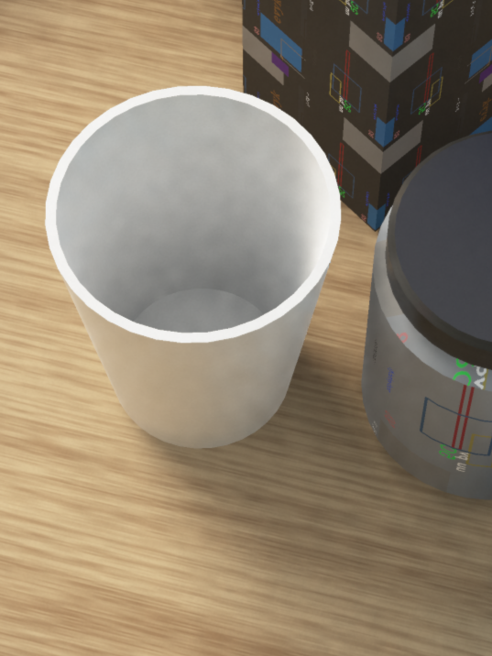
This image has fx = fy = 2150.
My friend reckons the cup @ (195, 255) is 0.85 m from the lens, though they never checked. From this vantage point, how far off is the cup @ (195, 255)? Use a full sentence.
The camera sees the cup @ (195, 255) at a depth of 0.702 m.

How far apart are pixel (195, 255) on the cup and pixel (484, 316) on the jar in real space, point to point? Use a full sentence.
Going straight from pixel (195, 255) on the cup to pixel (484, 316) on the jar covers 0.134 m.

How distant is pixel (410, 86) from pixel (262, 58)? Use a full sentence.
A straight line from pixel (262, 58) to pixel (410, 86) would be 0.068 m long.

